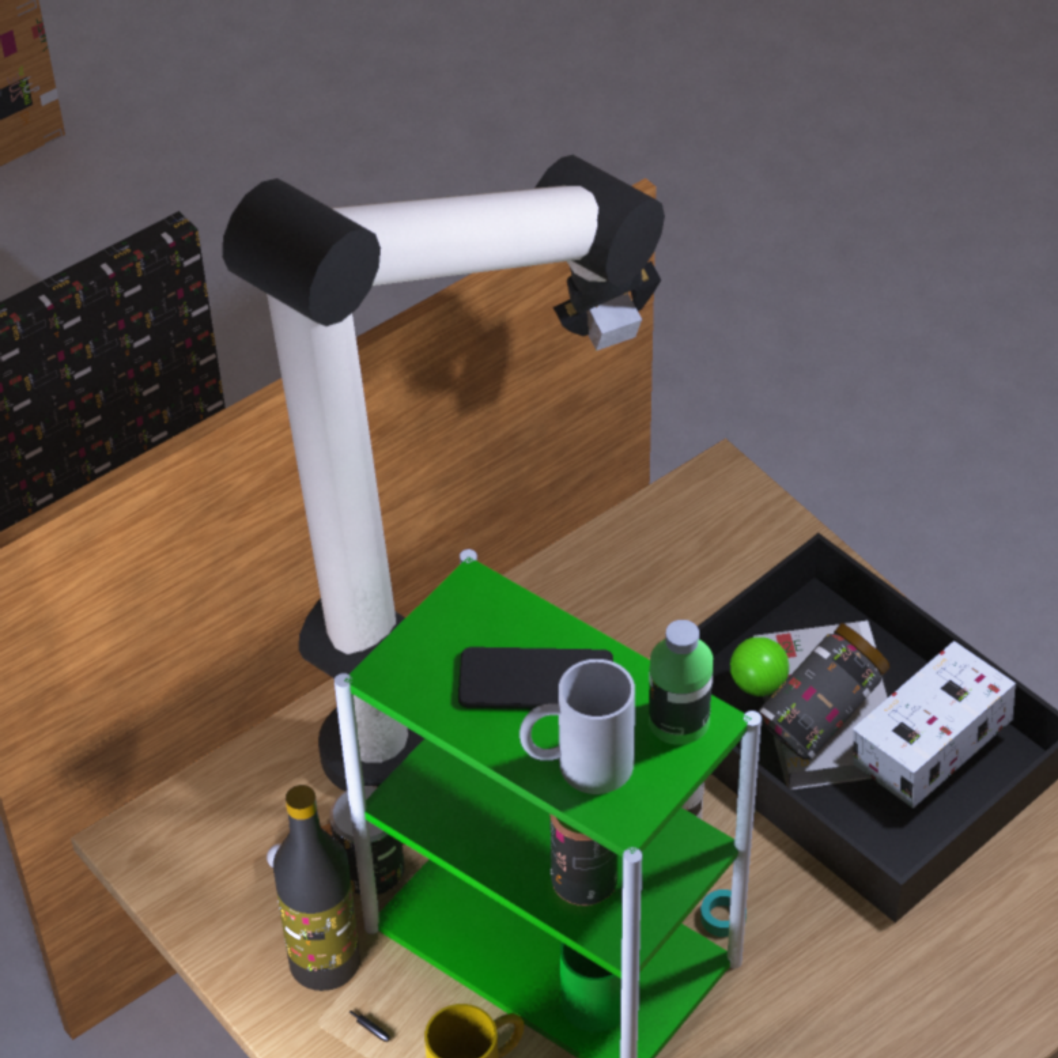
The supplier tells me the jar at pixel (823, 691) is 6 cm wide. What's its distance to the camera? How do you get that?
Real span ≈ 6.0 cm (your figure)
Edges: (798, 668), (851, 715)
Span in the image = √((851 - 798)² + (715 - 668)²) = 71 px
Focal length ≈ 2750 px
Depth = focal length · real span / span in the image = 2750 · 6.0 / 71 = 232.4 cm
